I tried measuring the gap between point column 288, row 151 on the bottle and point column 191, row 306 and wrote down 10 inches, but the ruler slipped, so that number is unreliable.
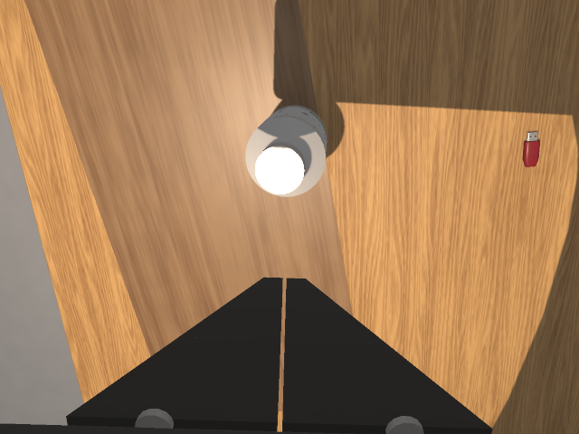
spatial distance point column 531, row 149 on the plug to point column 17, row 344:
58 inches
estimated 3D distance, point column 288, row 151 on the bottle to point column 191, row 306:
9 inches
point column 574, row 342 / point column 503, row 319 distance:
3 inches
